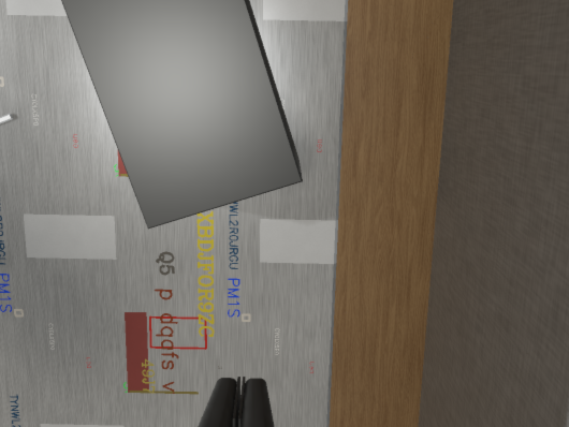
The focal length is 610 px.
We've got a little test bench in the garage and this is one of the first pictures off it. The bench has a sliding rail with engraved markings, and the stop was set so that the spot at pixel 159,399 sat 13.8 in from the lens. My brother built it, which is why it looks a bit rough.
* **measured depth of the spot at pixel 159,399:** 13.8 in.
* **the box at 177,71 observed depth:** 9.7 in.
